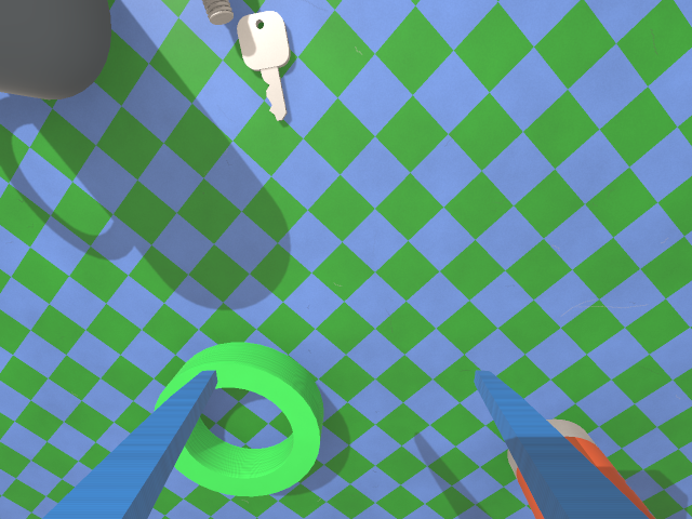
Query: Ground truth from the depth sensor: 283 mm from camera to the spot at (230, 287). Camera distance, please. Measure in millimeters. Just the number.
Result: 283
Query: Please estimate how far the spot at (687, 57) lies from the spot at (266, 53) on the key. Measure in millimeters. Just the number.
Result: 278
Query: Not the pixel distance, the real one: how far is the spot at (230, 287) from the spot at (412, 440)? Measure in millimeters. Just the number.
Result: 230
